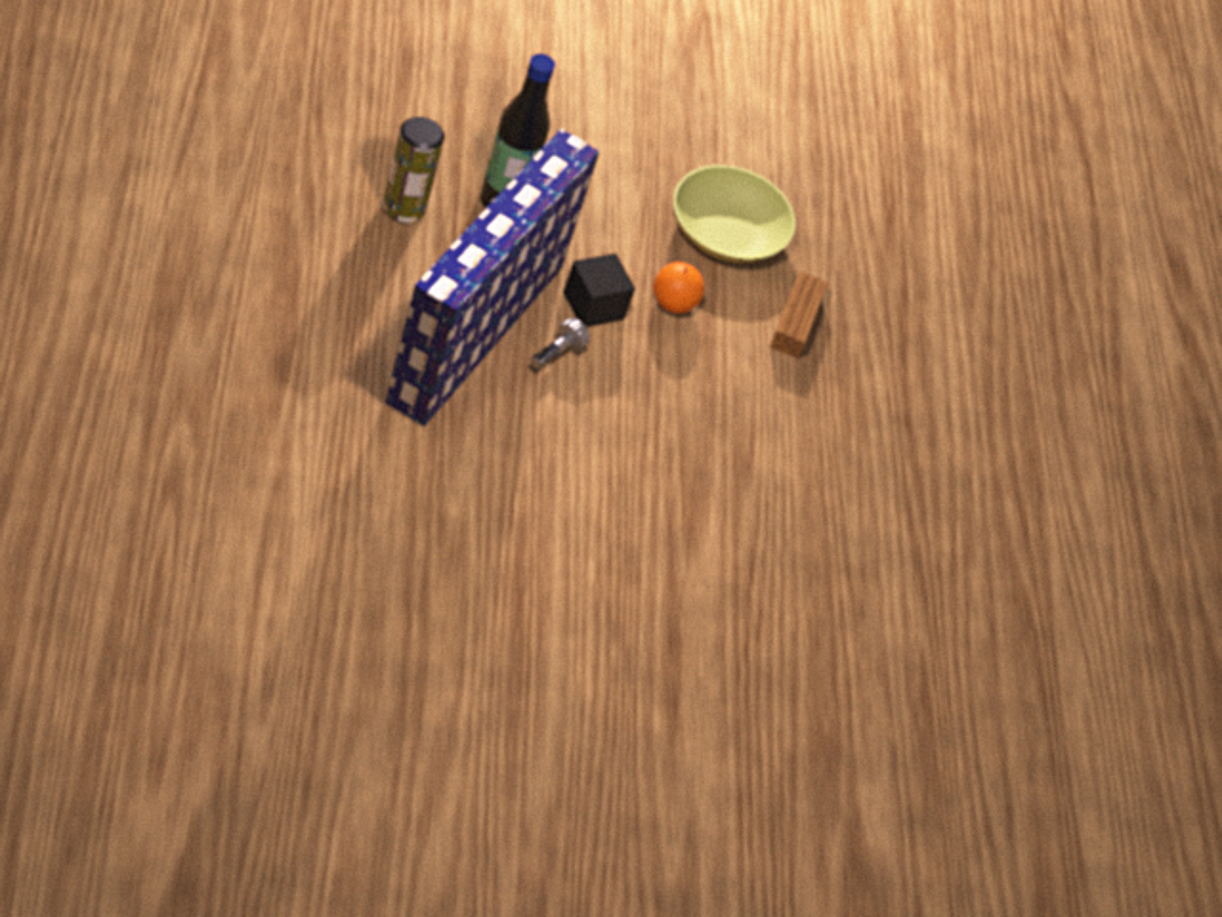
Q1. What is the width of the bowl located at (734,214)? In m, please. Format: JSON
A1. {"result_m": 0.15}

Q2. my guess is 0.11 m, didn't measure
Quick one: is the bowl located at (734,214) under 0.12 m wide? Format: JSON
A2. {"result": false}

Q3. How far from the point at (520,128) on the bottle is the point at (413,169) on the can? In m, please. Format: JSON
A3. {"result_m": 0.13}

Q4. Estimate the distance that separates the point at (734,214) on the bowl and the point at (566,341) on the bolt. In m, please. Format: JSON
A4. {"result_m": 0.35}

